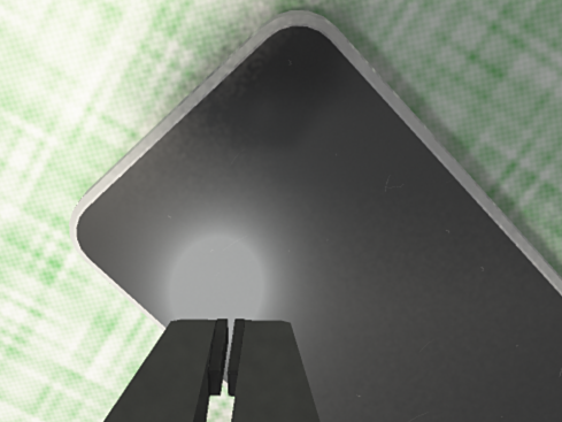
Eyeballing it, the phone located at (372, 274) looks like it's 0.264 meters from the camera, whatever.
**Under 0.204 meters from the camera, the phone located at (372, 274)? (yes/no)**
yes

